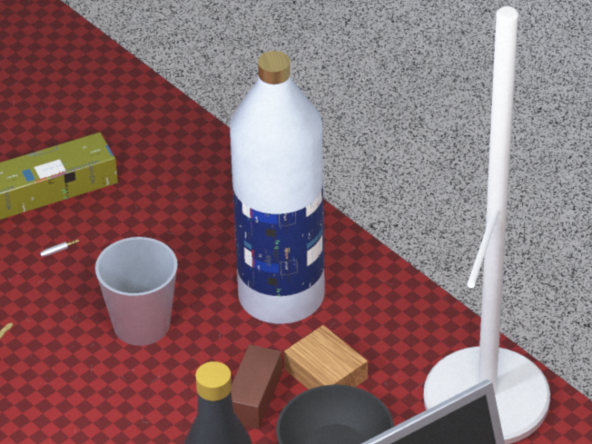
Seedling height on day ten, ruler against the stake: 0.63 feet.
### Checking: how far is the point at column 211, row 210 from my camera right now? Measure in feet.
8.5 feet

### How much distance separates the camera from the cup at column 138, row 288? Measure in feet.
8.1 feet

